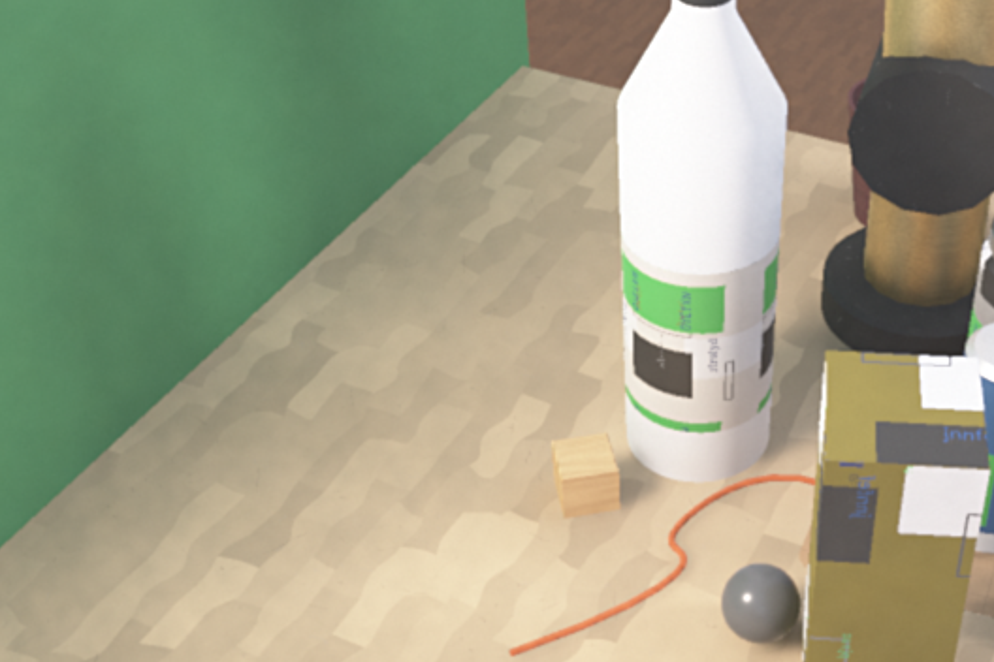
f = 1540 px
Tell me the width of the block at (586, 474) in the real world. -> Maybe 3.5 cm.
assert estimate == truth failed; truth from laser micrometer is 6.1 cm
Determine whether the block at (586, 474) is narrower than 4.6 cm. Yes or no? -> No
